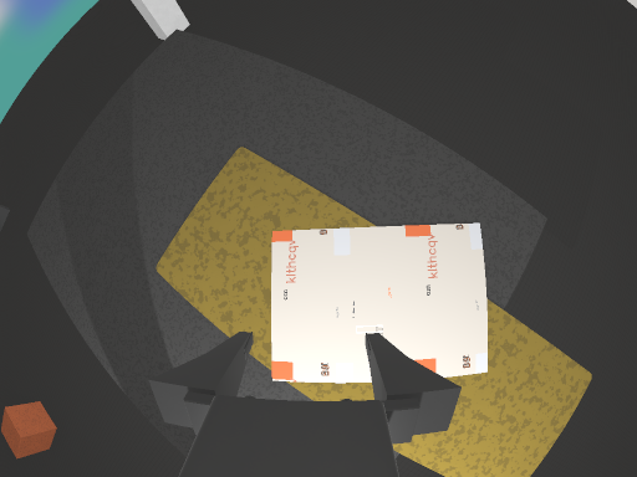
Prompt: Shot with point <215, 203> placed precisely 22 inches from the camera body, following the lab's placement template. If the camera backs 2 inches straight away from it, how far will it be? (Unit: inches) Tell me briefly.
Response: It works out to 24 inches.

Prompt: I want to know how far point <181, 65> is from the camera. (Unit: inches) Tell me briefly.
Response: That's 26.5 inches.

